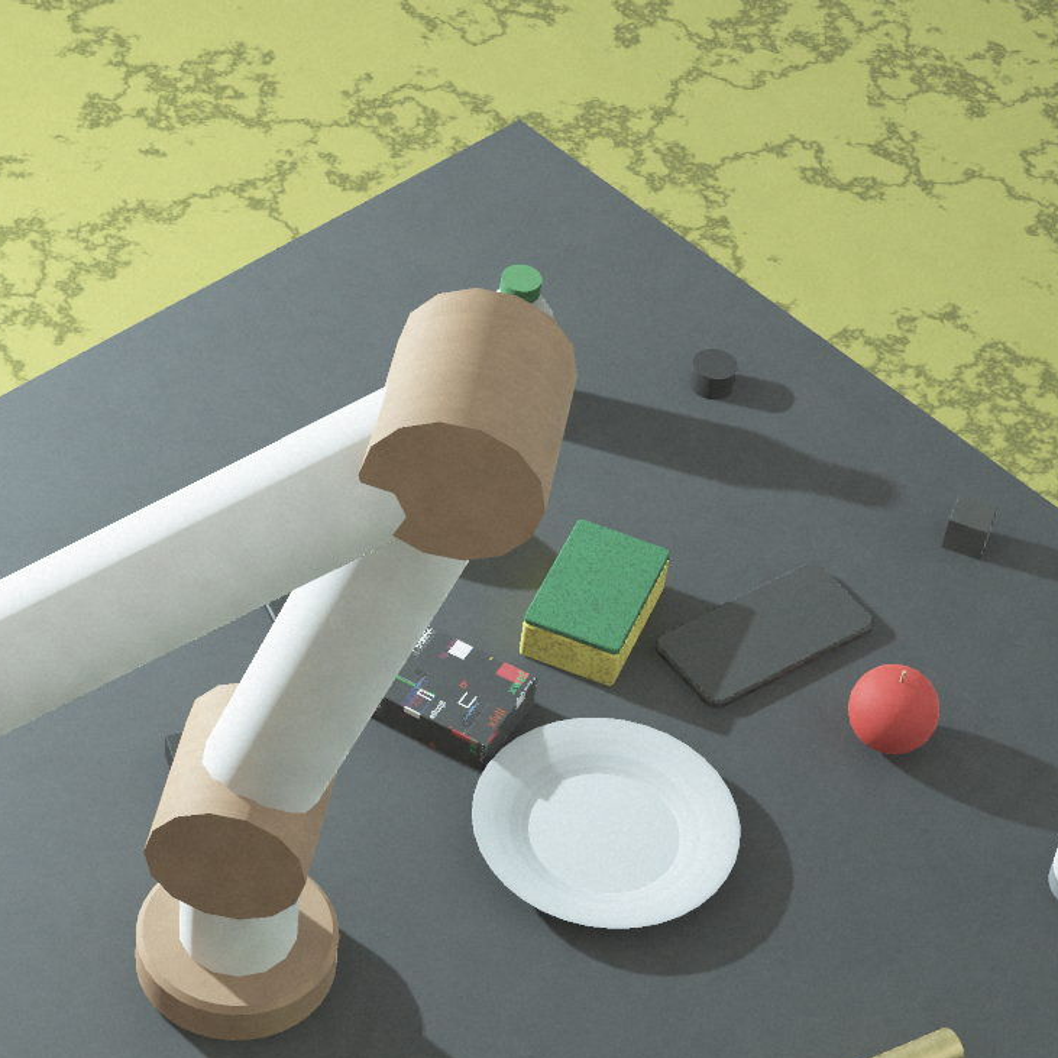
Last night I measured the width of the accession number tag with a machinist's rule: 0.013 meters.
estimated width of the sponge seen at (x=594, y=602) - 0.08 meters
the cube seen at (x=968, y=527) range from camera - 2.32 meters
